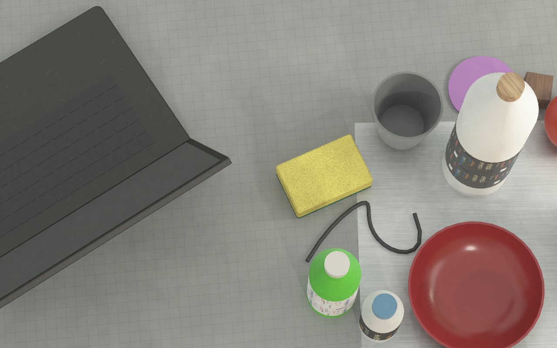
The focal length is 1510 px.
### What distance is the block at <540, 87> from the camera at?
~2 meters

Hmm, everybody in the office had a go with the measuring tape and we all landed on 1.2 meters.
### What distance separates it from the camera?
1.2 meters

